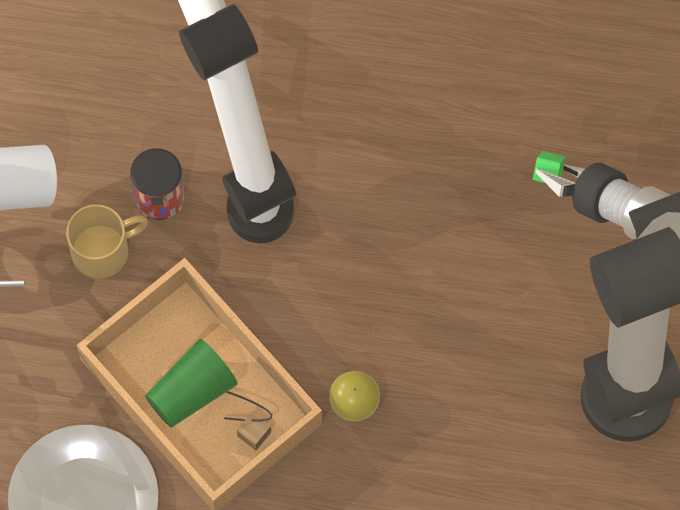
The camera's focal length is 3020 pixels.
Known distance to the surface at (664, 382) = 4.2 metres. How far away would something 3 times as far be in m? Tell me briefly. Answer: That comes to 12.6 metres.
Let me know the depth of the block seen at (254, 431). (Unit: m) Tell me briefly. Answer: It's 4.28 metres away.
